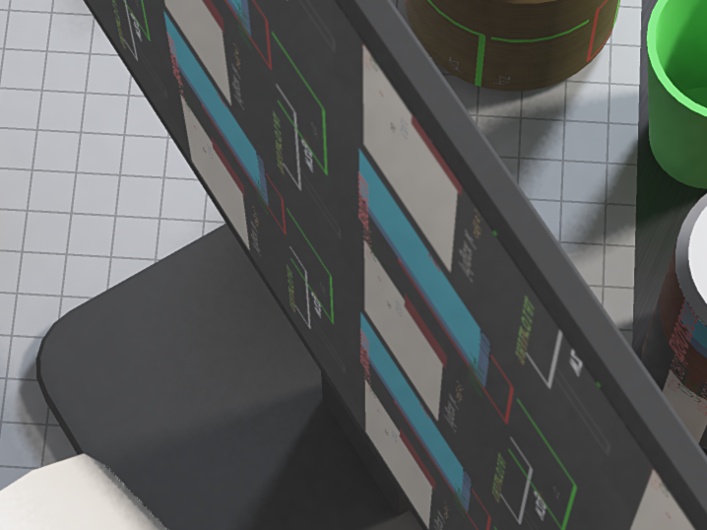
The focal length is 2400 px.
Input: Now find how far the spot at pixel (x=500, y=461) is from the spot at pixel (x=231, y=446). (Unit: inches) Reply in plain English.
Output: I get 11.4in.
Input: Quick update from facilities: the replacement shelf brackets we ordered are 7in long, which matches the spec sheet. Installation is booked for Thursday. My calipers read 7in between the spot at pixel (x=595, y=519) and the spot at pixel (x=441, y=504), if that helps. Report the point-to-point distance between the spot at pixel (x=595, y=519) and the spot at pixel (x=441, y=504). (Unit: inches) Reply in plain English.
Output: Straight line: 7in.
